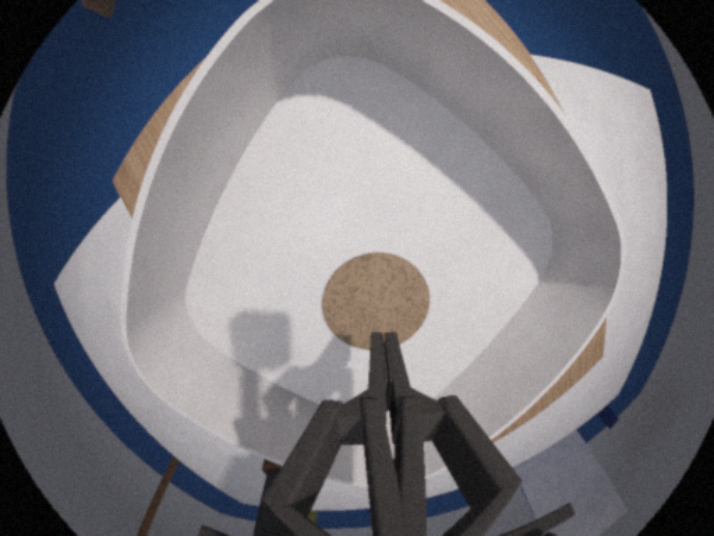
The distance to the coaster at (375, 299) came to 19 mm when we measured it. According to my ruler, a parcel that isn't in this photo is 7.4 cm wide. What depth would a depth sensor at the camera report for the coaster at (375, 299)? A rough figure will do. That 19 mm doesn't fit this picture. I'd estimate 19 cm.
